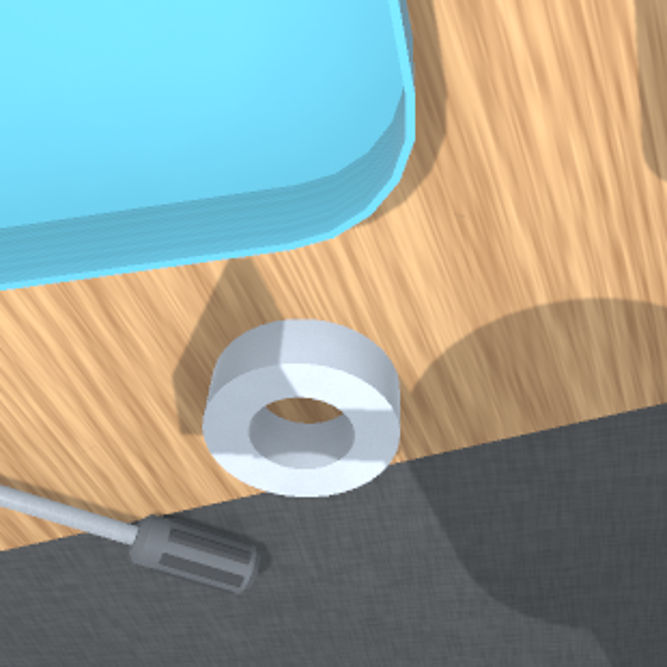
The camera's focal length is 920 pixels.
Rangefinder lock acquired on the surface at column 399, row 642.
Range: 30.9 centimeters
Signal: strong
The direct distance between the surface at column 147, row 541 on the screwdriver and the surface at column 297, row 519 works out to 4.1 centimeters.
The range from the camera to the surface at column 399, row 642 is 30.9 centimeters.
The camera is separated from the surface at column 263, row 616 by 30.1 centimeters.
